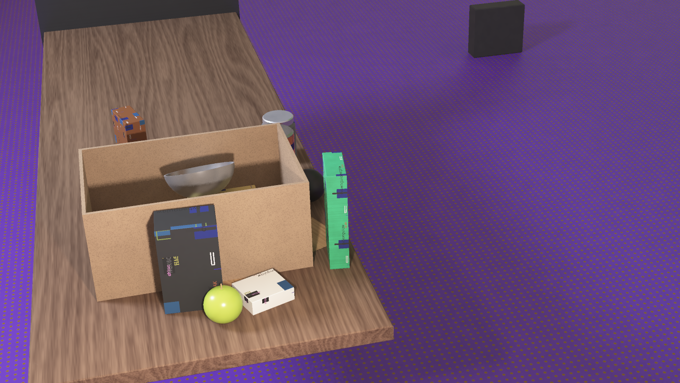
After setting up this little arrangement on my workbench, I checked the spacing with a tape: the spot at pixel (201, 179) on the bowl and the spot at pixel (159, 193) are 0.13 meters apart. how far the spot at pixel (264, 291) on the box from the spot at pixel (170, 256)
0.12 meters
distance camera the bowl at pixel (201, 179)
1.28 meters
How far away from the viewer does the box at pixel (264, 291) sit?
1.21 meters
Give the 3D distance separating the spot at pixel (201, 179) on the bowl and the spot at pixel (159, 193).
0.13 meters
